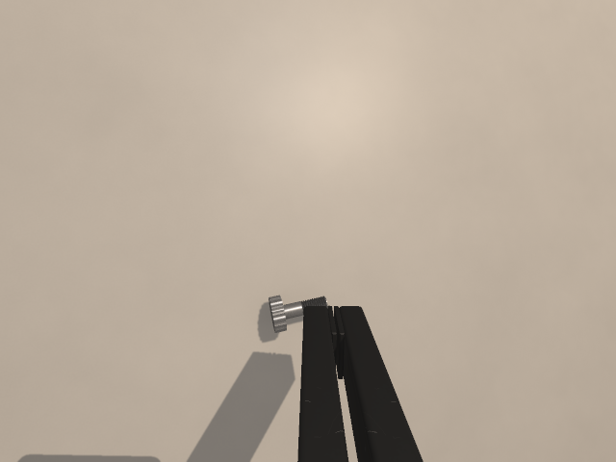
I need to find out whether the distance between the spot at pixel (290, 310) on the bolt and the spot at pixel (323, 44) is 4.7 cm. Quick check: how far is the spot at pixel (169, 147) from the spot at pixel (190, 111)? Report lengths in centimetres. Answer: around 2.4 centimeters
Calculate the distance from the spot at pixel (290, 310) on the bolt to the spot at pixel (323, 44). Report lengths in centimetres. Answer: around 16.6 centimeters
